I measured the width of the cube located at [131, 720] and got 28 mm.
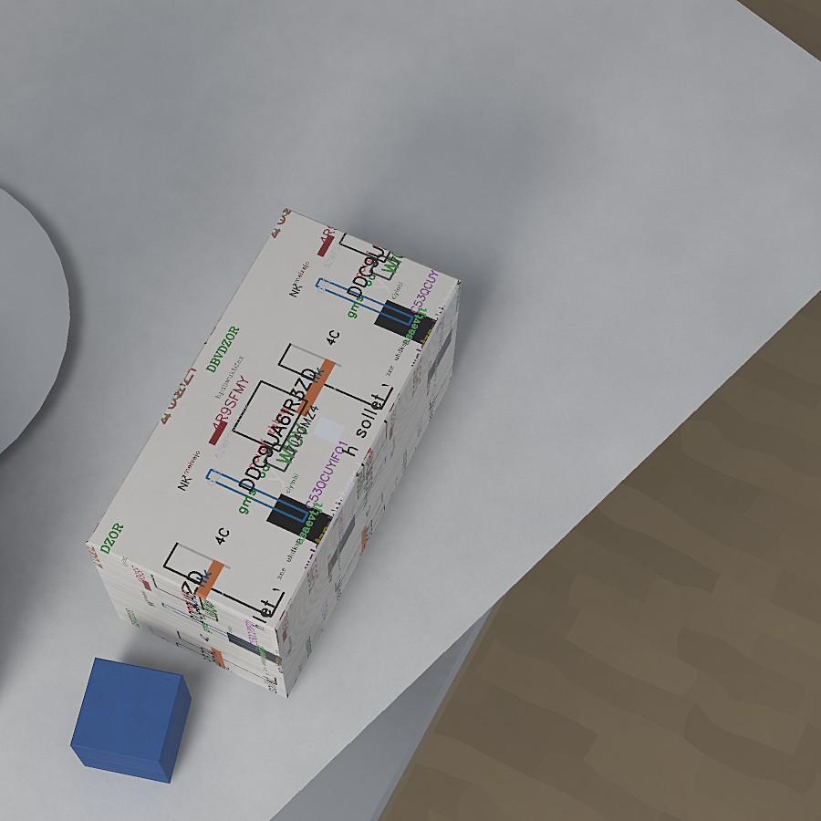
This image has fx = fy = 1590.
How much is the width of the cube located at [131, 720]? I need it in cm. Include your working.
True span = 2.8 cm (from the question)
So the width is 2.8 cm.
